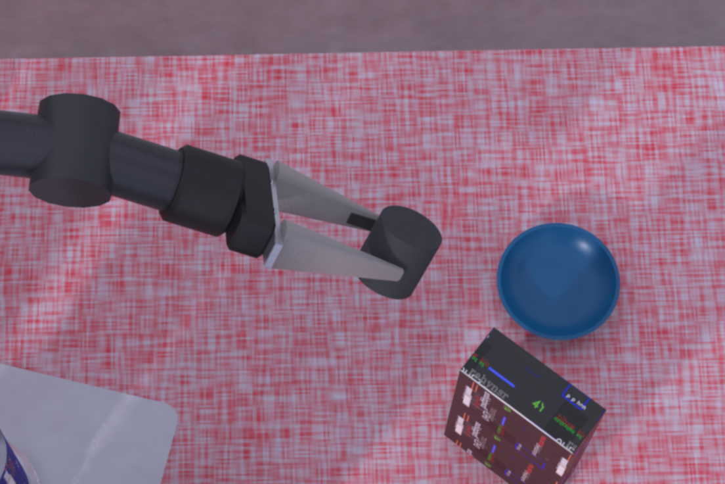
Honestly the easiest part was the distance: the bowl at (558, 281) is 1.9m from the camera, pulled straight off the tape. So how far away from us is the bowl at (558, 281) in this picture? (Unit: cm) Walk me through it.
Distance from the camera ≈ 190.0 cm (as stated)
So the depth is 190.0 cm.
